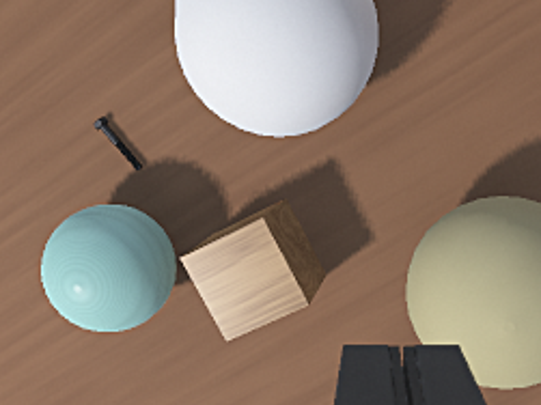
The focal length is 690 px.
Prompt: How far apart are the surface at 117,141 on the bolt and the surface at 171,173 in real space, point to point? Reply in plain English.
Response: My estimate is 0.021m.

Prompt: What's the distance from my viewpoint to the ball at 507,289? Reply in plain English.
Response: About 0.17m.

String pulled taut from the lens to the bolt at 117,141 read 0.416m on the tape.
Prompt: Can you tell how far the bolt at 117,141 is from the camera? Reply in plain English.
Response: You said it's 0.416m.

